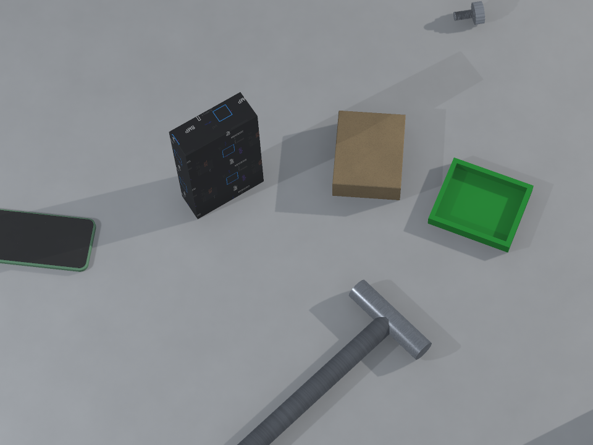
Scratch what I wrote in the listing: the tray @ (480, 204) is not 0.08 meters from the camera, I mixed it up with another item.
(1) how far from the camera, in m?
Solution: approx. 1.87 meters
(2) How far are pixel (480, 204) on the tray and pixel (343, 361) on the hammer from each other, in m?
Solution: approx. 0.27 meters
